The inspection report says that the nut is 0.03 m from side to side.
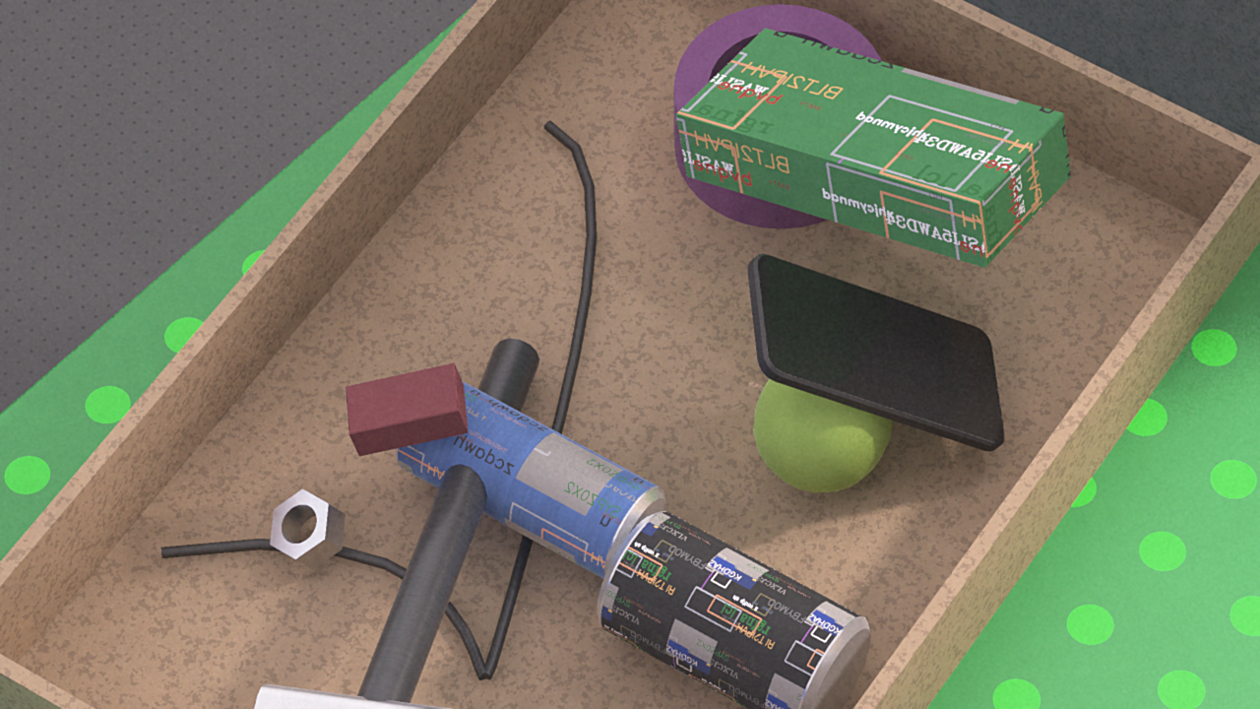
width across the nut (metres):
0.03
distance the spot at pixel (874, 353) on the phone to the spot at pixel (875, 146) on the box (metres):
0.08
